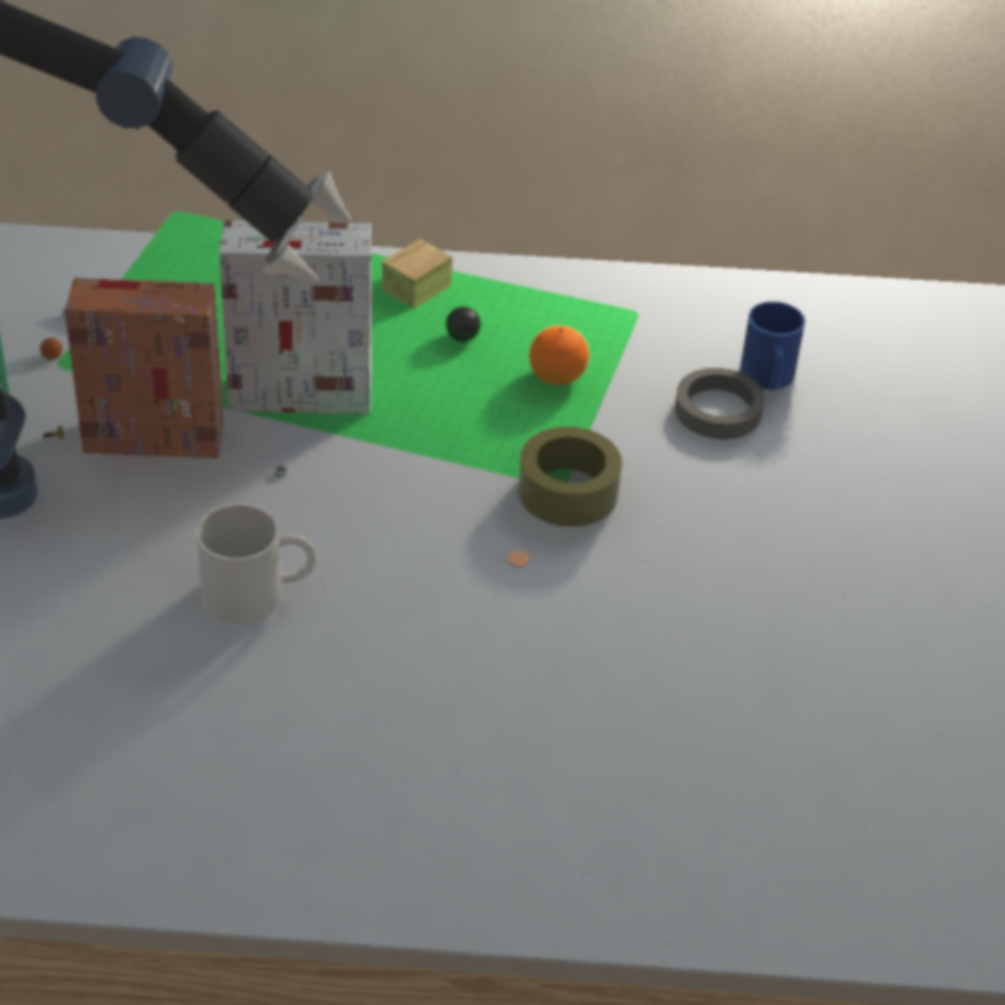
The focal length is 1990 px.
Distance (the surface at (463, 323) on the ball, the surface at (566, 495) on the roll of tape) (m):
0.33
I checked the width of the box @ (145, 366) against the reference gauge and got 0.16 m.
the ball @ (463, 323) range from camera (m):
2.35
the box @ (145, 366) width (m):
0.16
